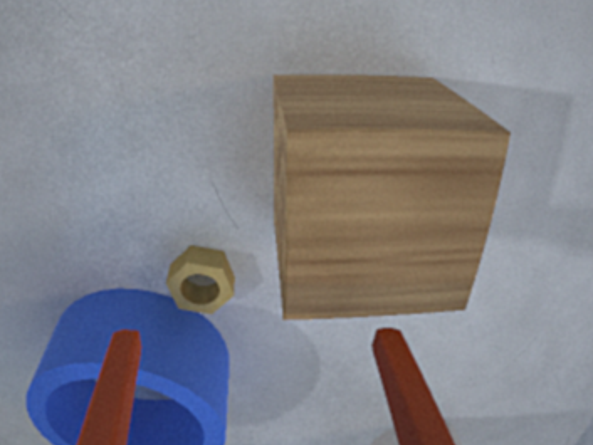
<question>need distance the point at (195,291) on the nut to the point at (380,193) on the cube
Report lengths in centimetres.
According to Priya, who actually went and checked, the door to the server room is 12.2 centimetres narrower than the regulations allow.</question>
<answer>about 11.2 centimetres</answer>
